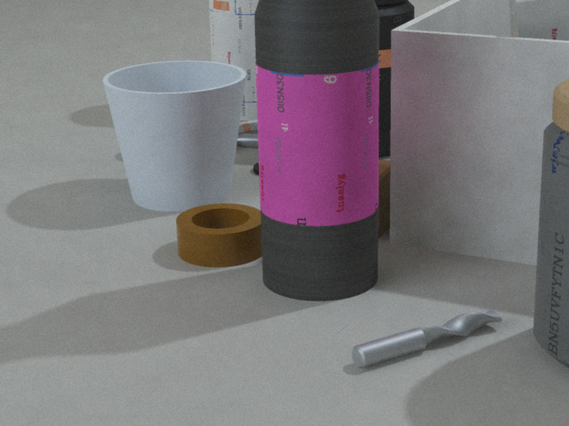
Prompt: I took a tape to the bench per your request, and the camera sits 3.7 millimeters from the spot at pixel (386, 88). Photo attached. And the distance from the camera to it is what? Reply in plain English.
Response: About 773 millimeters, going by the photo. Is 3.7 millimeters a typo?

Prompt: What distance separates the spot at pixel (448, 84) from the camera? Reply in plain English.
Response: Its depth is about 599 millimeters.

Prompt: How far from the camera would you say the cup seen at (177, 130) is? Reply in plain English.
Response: The camera is 674 millimeters from the cup seen at (177, 130).

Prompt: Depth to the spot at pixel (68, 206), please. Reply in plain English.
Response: Depth: 714 millimeters.

